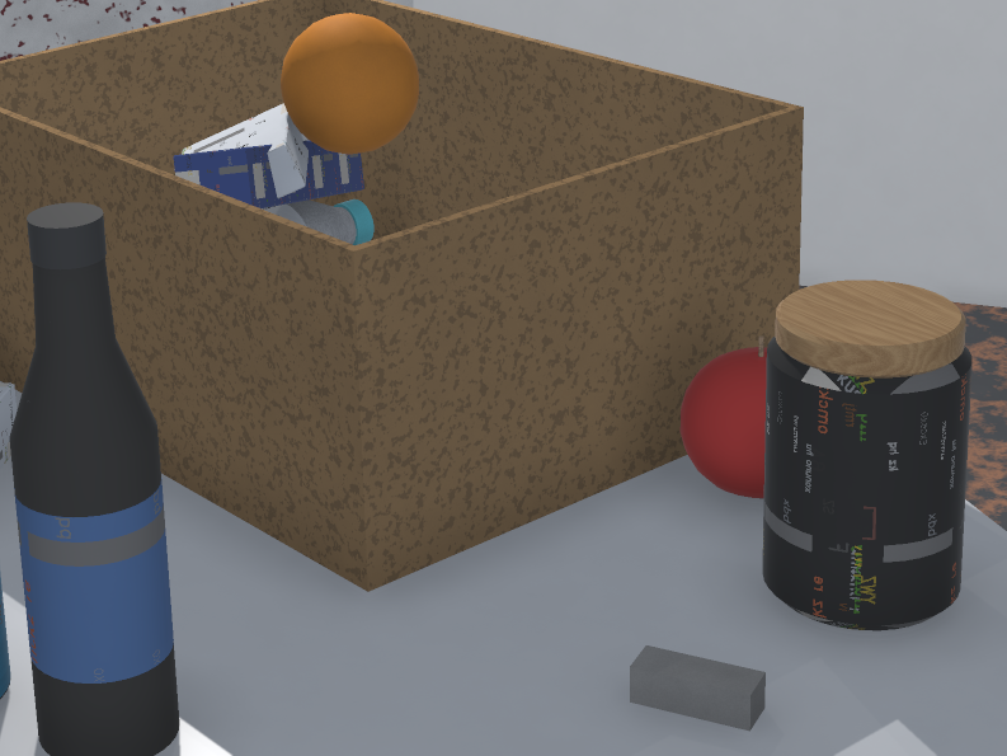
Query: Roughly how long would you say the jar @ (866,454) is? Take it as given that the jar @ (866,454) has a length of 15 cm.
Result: 15 cm
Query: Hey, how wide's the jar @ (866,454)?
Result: 8.3 cm
